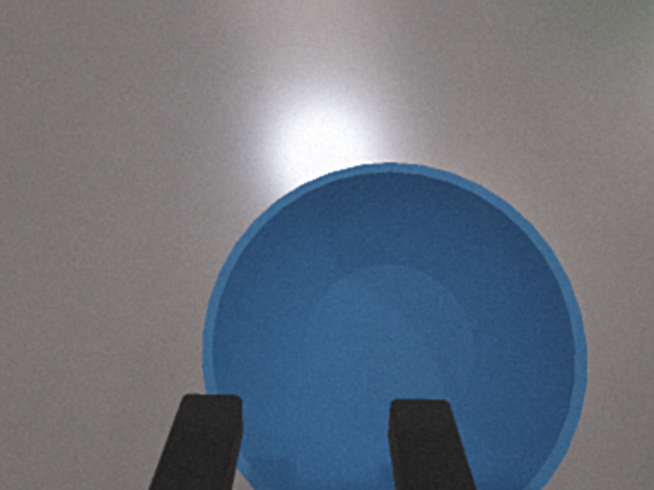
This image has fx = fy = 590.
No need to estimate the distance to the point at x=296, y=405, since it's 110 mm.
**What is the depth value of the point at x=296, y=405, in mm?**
110 mm from the camera.

